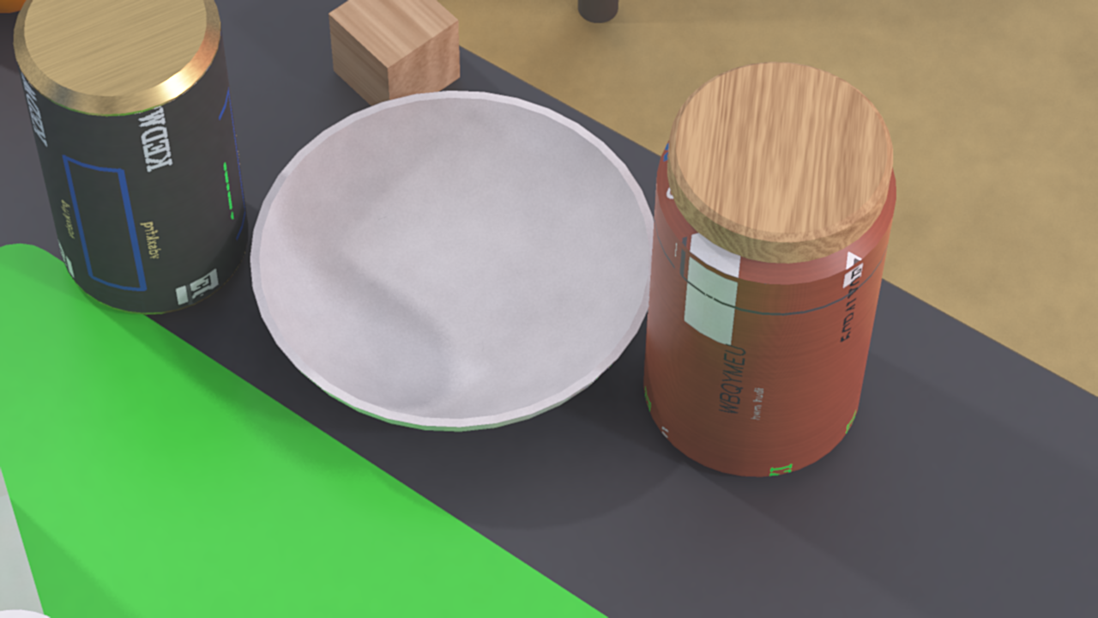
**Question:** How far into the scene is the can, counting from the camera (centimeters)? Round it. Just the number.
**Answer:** 92

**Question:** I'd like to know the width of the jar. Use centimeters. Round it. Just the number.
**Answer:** 7

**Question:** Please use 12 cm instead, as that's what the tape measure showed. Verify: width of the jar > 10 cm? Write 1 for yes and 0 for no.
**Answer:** 1

